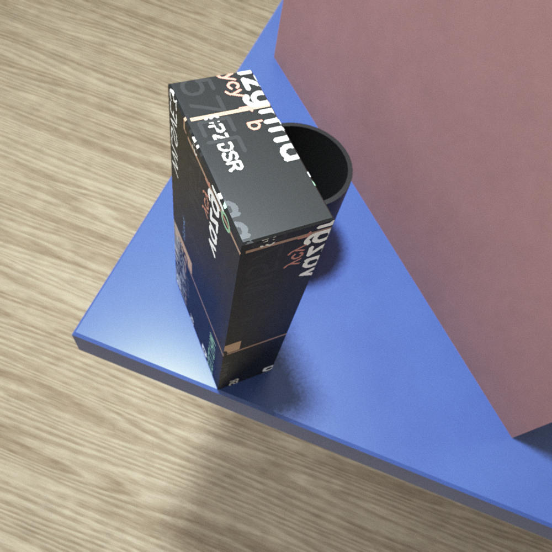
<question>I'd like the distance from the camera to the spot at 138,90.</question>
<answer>173.3 centimeters or so.</answer>
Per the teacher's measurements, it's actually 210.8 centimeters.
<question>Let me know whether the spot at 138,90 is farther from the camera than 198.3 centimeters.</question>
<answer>Yes</answer>
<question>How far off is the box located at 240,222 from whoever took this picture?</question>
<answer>The depth is 22 centimeters.</answer>
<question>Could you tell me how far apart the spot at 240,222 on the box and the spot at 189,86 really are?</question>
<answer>I get 8.4 centimeters.</answer>
